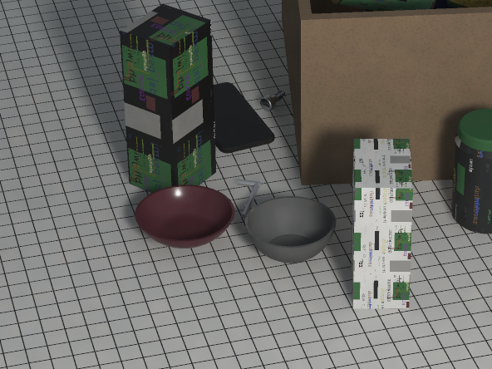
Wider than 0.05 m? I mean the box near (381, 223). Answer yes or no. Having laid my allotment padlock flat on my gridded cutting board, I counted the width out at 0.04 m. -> Yes.
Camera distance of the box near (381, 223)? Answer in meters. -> 2.01 m.
